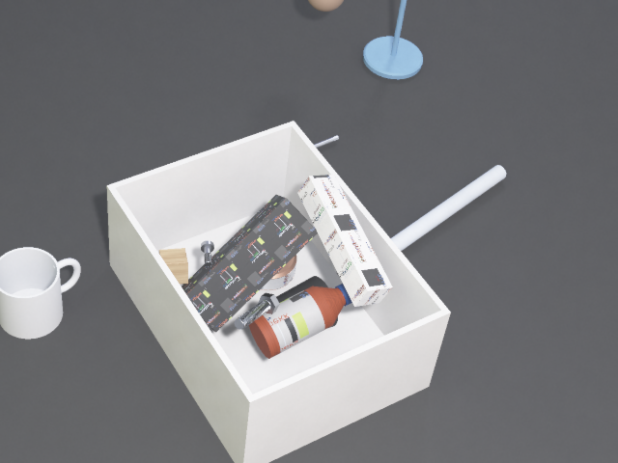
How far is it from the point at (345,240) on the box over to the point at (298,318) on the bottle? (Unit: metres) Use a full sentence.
The distance from the point at (345,240) on the box to the point at (298,318) on the bottle is 0.12 meters.
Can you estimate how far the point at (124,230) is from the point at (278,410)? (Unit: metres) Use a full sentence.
A straight line from the point at (278,410) to the point at (124,230) would be 0.35 meters long.
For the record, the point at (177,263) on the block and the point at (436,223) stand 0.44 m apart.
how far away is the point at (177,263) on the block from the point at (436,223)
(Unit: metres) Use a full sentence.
The straight-line distance between the point at (177,263) on the block and the point at (436,223) is 0.44 meters.
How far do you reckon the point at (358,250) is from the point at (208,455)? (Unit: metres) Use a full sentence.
The Euclidean distance from the point at (358,250) to the point at (208,455) measures 0.34 meters.
